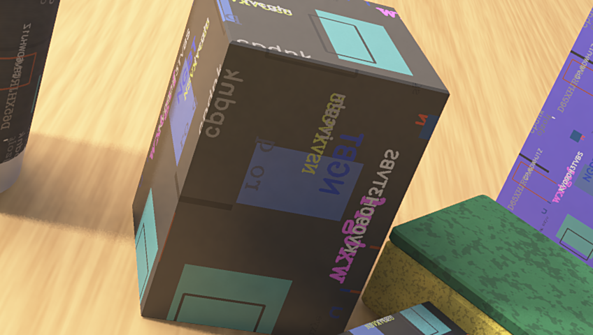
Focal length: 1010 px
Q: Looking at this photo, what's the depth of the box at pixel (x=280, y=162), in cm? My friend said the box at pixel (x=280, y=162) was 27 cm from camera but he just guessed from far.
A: The distance between the lens and the box at pixel (x=280, y=162) is 33.4 cm.
